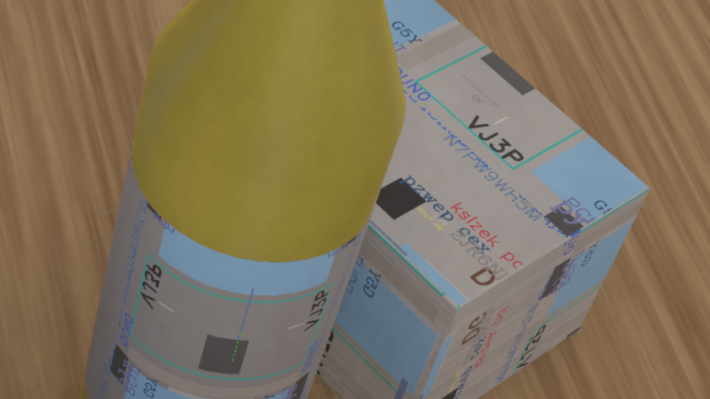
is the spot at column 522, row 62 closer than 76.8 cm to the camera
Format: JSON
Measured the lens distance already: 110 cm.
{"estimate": false}
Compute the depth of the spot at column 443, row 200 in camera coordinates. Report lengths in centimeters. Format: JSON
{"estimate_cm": 84.5}
